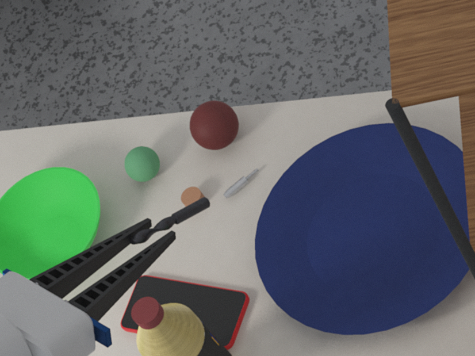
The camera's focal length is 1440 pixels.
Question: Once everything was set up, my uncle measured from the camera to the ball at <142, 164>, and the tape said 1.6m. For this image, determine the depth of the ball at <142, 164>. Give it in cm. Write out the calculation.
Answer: Depth = 160.0 cm (your figure)
There's nothing to calculate: the depth is 160.0 cm.
